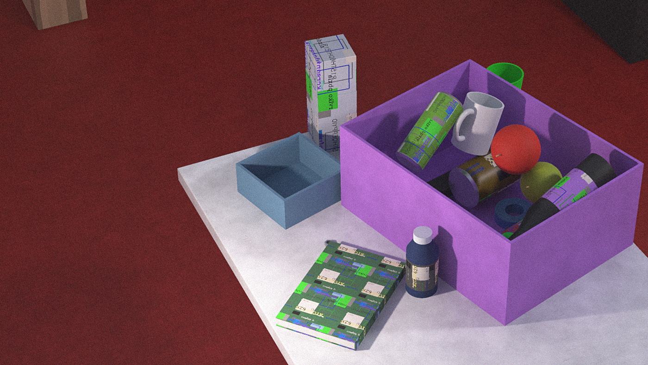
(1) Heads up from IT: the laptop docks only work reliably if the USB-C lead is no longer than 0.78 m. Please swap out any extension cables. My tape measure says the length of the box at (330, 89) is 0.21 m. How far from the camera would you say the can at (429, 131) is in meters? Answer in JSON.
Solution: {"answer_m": 2.5}
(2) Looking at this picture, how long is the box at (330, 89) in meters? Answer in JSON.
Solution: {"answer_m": 0.21}
